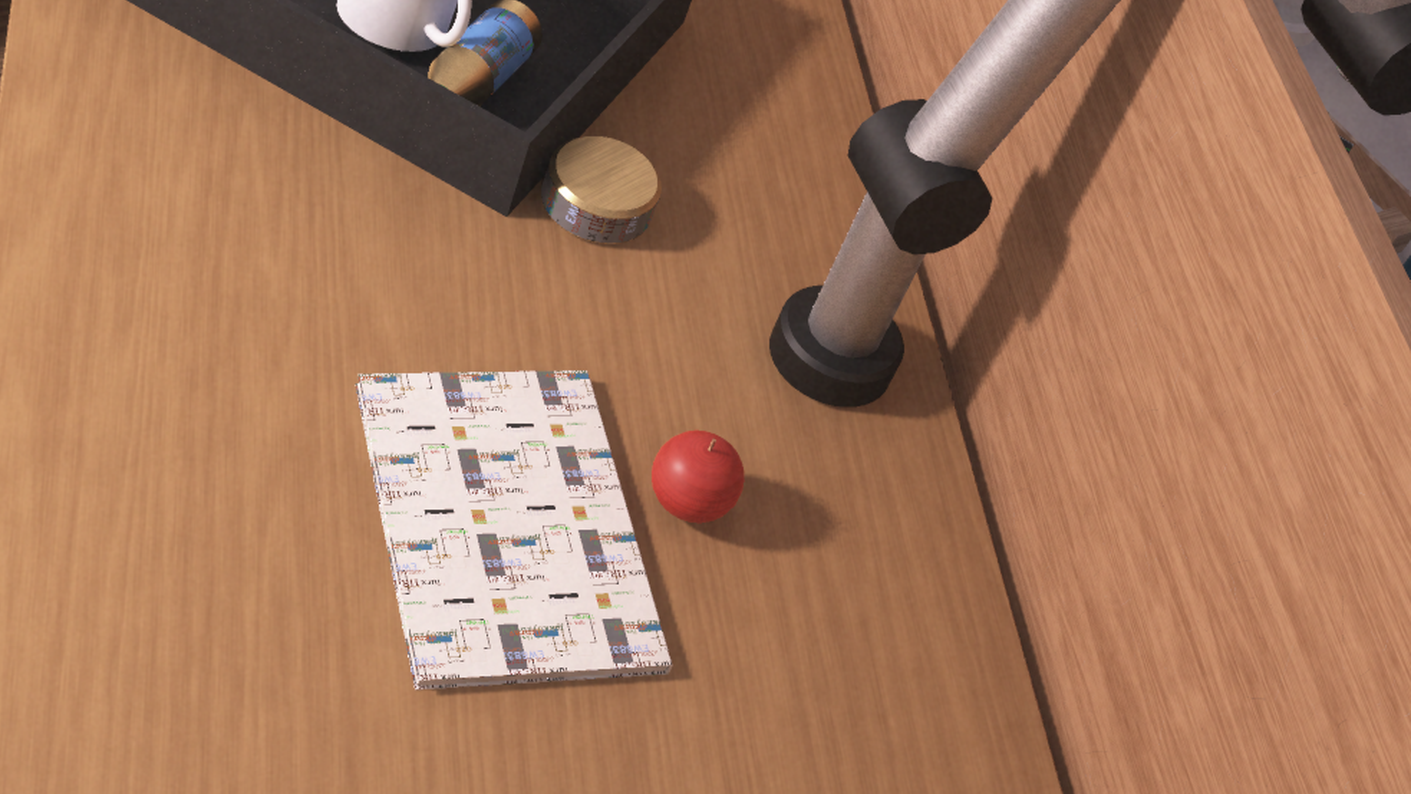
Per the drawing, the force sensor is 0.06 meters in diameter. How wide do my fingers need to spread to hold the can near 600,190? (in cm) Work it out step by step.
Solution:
Depth ≈ 157.2 cm
Opposite edges: (547, 172), (655, 208)
Size in pixels = √((655 - 547)² + (208 - 172)²) = 114 px
Focal length ≈ 2170 px
Physical size = depth · size in pixels / focal length = 157.2 · 114 / 2170 = 8.3 cm
